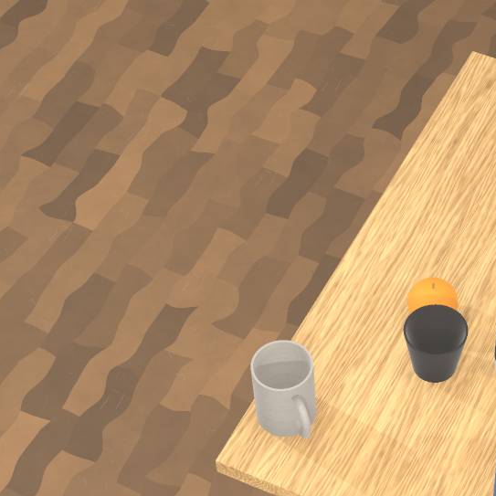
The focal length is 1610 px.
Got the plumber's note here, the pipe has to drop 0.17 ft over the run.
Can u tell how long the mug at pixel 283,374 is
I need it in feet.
0.4
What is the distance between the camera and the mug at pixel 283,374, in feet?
6.9
